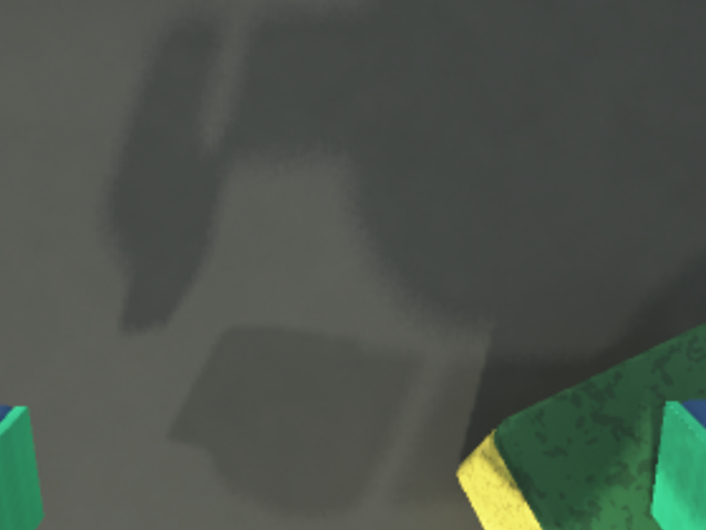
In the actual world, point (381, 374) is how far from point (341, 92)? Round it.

8 centimetres.

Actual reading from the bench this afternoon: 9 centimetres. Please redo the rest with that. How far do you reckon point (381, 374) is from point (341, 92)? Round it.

9 centimetres.

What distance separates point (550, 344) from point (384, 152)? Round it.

7 centimetres.

